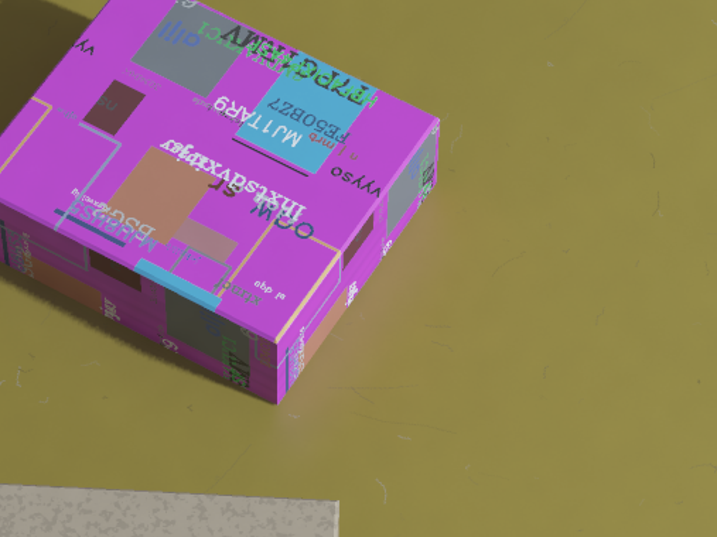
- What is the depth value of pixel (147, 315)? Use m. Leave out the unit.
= 0.797
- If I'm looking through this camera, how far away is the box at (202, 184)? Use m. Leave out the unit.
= 0.797
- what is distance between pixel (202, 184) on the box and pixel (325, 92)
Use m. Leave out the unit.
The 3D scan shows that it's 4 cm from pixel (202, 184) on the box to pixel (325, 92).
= 0.04
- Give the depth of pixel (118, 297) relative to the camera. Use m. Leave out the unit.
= 0.812
